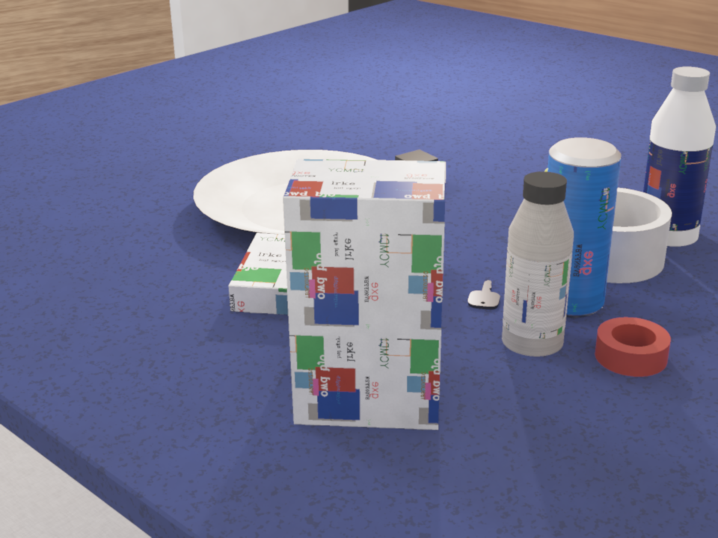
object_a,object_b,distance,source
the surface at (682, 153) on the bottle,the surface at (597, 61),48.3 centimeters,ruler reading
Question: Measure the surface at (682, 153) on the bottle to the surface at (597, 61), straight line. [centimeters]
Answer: 48.3

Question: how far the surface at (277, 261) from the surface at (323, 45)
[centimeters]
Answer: 61.3

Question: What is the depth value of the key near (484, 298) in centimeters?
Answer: 65.9

